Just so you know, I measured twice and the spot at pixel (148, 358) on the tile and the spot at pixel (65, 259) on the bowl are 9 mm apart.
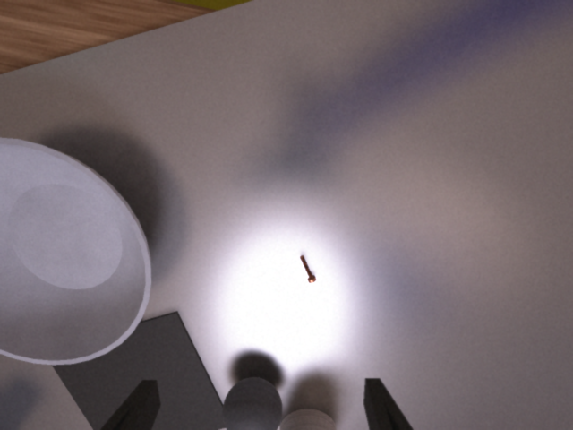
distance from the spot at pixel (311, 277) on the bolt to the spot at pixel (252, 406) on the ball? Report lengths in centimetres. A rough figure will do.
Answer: around 9 cm
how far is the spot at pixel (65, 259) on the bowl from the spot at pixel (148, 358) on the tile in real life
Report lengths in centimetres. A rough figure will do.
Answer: It looks closer to 9 cm, so I'd double-check that 9 mm.
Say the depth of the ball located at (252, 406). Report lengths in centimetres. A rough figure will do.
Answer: around 23 cm
